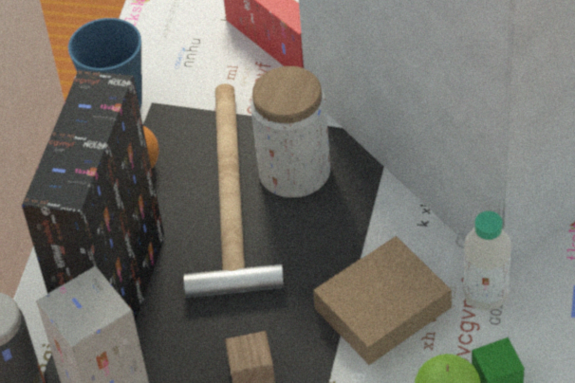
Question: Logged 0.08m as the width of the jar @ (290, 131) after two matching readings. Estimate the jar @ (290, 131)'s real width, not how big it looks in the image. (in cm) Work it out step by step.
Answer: True span ~ 8.0 cm (your figure)
Answer: 8.0 cm
